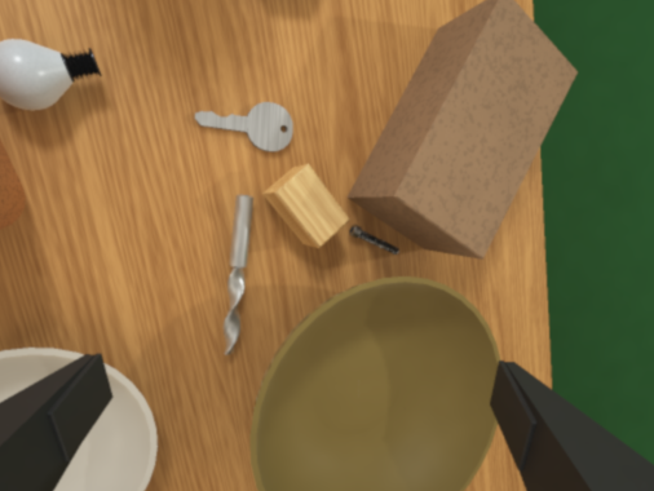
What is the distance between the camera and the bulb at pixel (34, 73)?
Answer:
0.173 m
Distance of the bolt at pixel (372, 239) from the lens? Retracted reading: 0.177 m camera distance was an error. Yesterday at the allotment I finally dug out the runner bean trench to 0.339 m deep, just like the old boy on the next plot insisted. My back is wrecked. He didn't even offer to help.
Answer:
0.259 m
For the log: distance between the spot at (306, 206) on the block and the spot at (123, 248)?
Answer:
0.092 m
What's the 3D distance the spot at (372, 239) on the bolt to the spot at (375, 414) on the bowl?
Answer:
0.113 m
